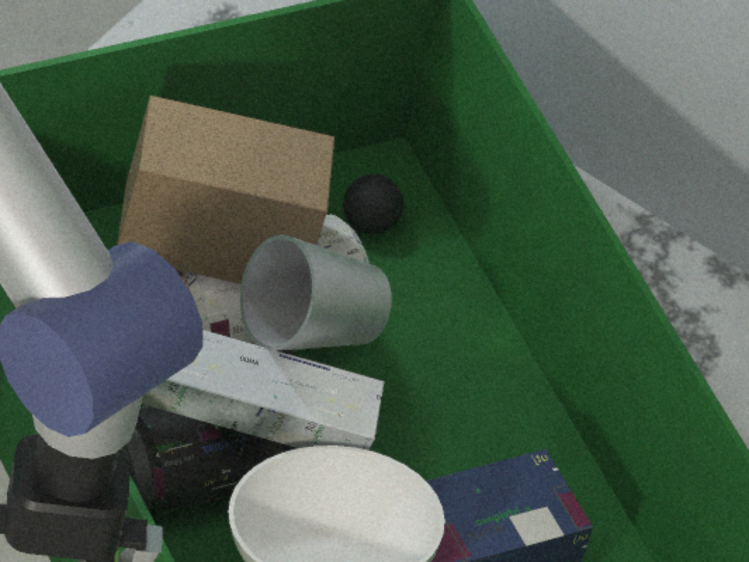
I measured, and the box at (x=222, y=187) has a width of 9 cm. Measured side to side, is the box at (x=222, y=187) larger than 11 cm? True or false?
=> False
